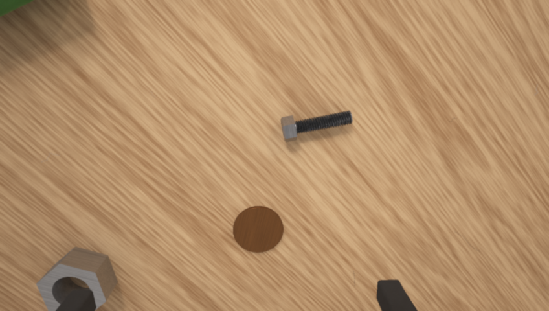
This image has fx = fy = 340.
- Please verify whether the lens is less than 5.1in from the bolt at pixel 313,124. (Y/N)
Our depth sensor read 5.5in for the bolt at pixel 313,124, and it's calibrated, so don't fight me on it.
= N
